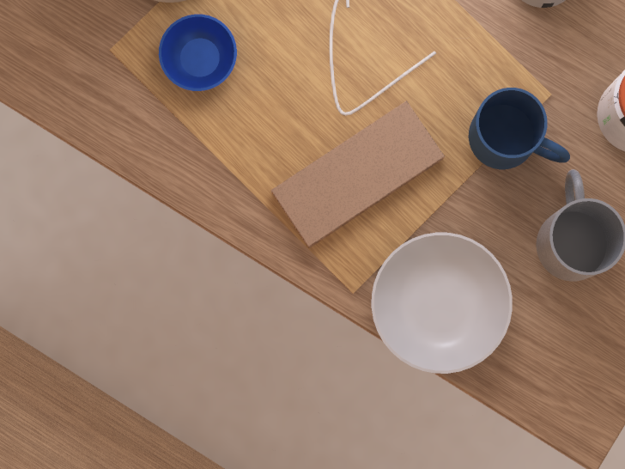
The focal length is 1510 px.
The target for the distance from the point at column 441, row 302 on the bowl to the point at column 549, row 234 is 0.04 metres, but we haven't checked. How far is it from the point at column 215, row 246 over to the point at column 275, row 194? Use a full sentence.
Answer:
A string stretched from the point at column 215, row 246 to the point at column 275, row 194 would measure 0.92 metres.
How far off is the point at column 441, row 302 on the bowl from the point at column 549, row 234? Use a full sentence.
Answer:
Going straight from the point at column 441, row 302 on the bowl to the point at column 549, row 234 covers 0.16 metres.
